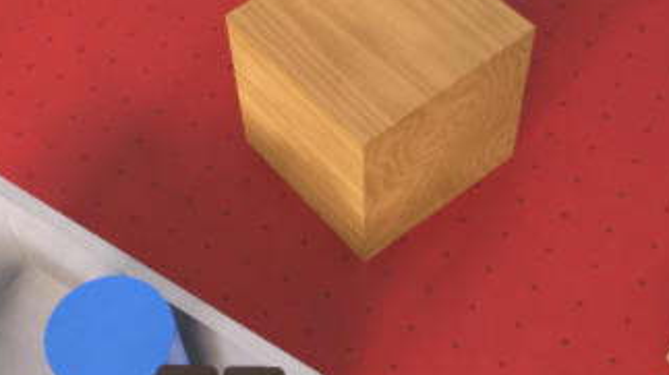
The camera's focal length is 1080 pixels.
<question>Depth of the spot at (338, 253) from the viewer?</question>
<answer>Close to 34.4 centimetres.</answer>
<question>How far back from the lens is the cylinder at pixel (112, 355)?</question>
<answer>26.2 centimetres from the camera.</answer>
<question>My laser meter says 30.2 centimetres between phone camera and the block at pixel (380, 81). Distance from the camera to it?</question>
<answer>The camera is 30.2 centimetres from the block at pixel (380, 81).</answer>
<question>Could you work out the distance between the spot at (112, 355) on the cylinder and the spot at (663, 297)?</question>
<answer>I get 16.8 centimetres.</answer>
